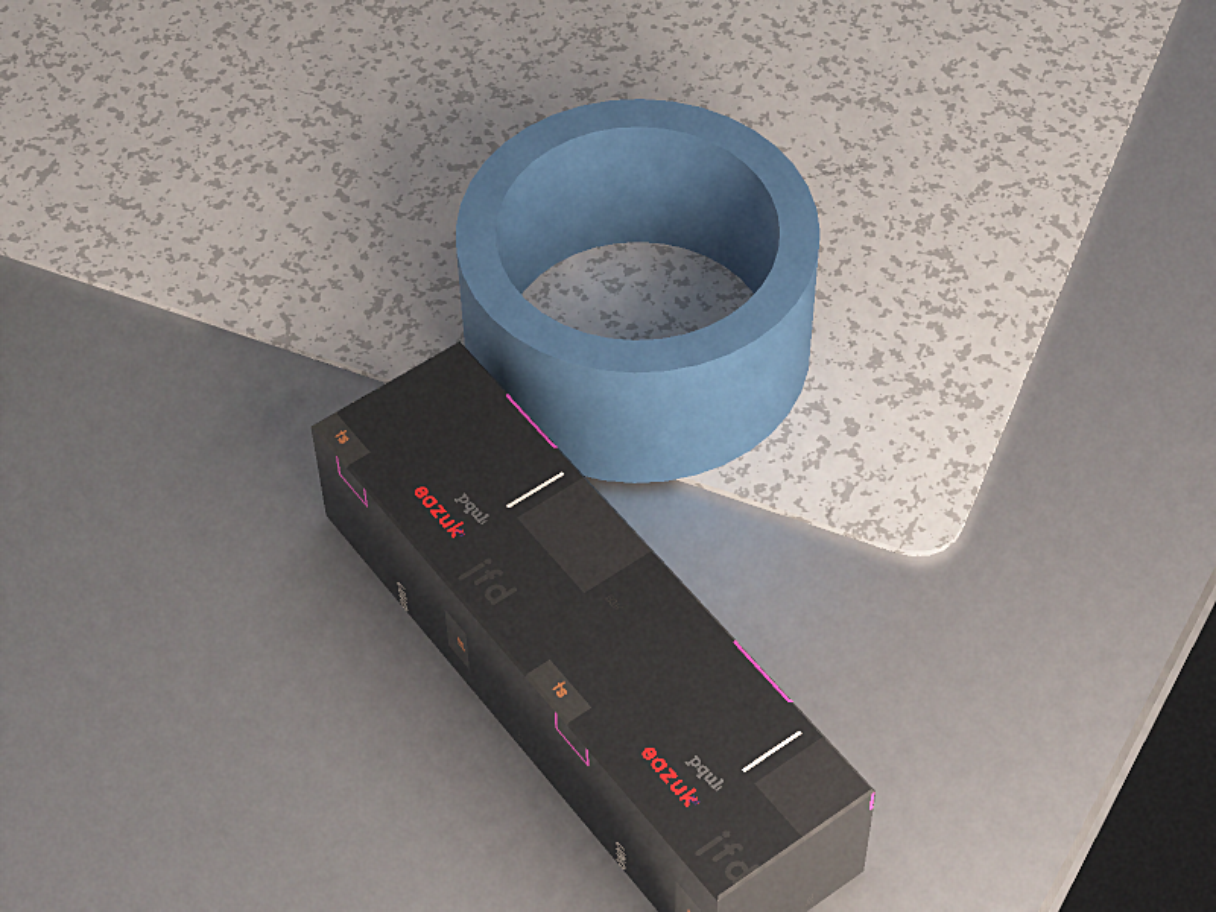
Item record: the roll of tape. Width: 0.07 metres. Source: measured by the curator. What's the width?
0.07 metres

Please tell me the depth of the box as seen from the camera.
0.462 metres

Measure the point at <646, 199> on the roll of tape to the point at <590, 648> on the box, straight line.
0.125 metres

